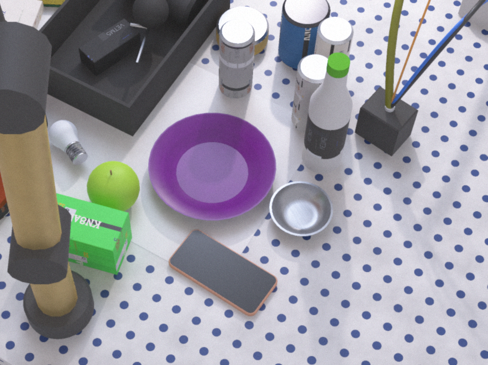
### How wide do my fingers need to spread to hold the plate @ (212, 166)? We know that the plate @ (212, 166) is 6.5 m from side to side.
I think there's been a mix-up: it looks like 0.19 m, not 6.5 m.

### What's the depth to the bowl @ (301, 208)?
Close to 1.45 m.

